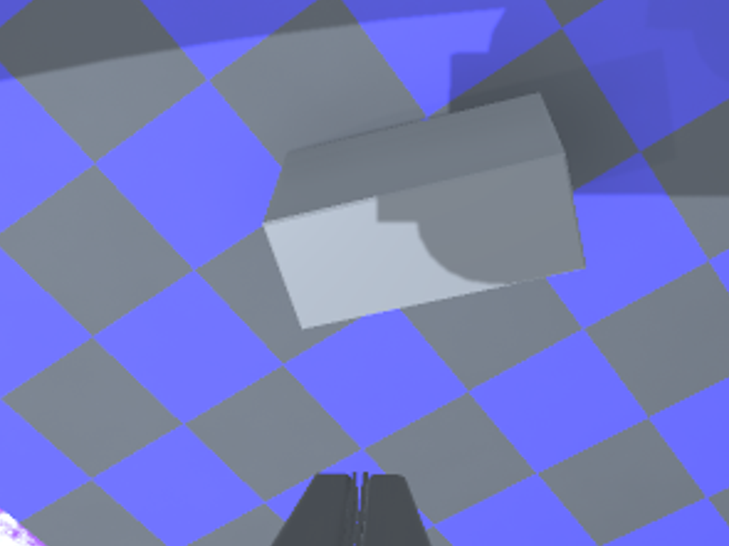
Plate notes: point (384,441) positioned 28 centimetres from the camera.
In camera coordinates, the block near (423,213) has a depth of 18.9 centimetres.
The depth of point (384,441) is 28 centimetres.
